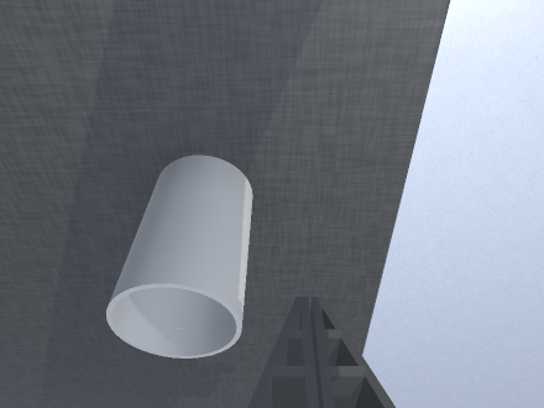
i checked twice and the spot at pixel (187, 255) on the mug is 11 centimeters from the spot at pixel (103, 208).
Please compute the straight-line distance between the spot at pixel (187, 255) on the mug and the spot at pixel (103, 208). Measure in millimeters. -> 110 mm
